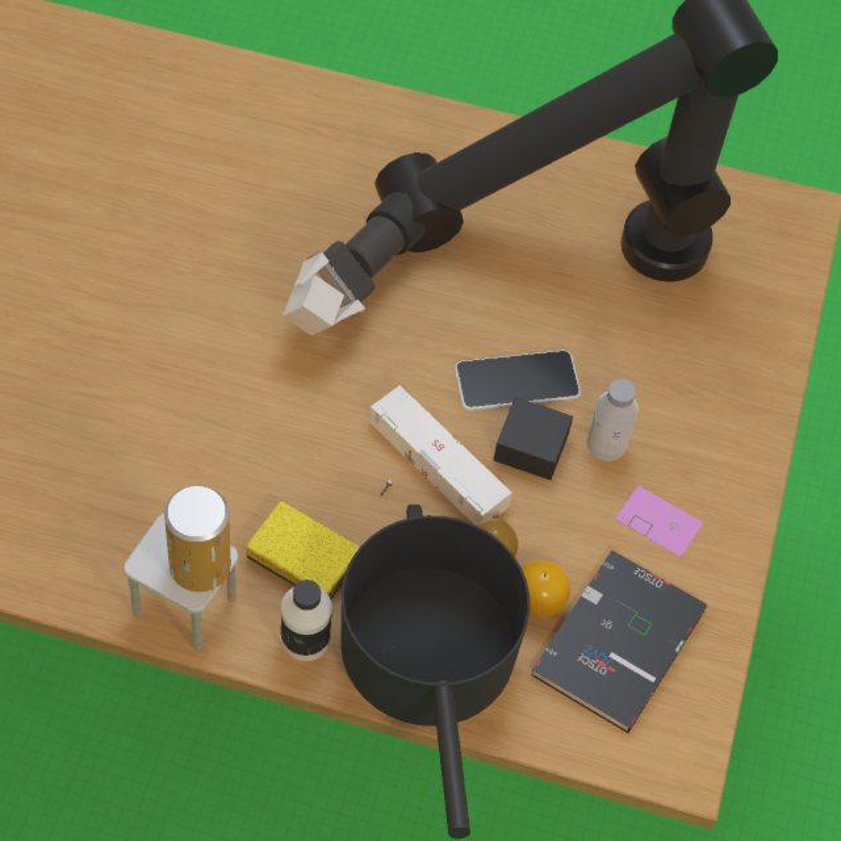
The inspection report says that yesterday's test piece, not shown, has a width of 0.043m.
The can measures 0.06m across.
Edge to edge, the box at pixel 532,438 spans 0.07m.
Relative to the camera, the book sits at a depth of 2.14m.
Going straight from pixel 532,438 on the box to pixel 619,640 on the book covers 0.26m.
